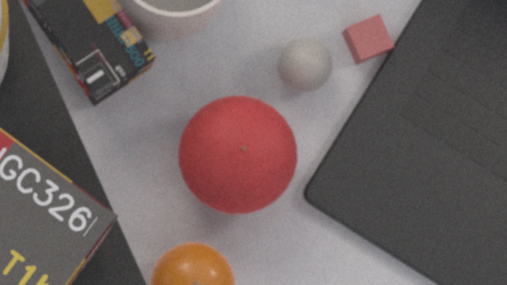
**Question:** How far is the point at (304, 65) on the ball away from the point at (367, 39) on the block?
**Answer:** about 0.05 m

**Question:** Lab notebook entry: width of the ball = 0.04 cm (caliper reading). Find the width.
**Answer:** 0.04 cm can't be right. It looks like about 0.04 m.

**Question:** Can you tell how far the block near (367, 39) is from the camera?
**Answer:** about 1.67 m

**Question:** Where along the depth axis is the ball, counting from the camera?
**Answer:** about 1.66 m

